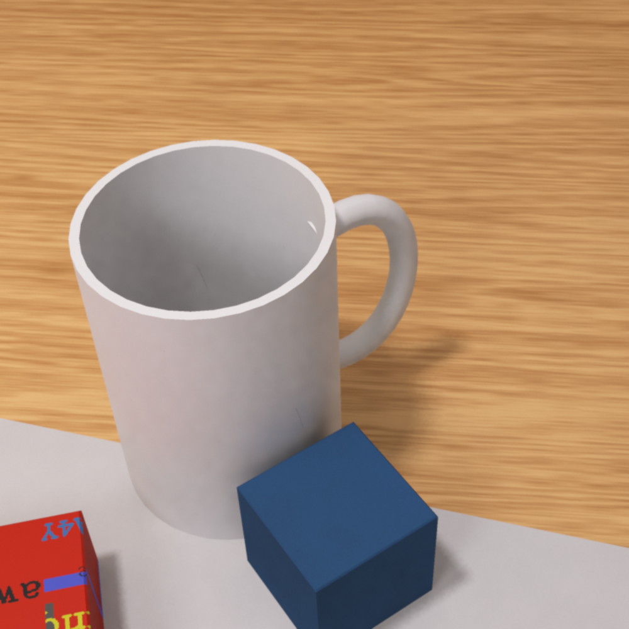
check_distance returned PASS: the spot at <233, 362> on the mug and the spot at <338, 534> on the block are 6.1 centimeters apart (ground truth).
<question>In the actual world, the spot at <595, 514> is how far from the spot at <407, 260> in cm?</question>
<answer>10.8</answer>
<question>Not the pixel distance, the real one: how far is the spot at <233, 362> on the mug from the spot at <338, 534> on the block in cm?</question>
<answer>6.1</answer>
